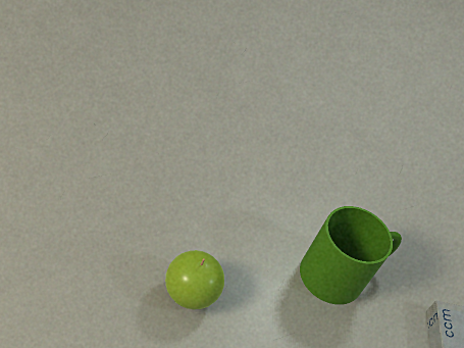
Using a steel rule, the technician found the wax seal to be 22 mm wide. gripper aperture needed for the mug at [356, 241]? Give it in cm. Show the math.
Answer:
Depth ≈ 91.9 cm
Endpoints: (317, 234), (372, 277)
Size in the image = √((372 - 317)² + (277 - 234)²) = 70 px
Focal length ≈ 760 px
True size = depth × size in the image / focal length = 91.9 × 70 / 760 = 8.5 cm
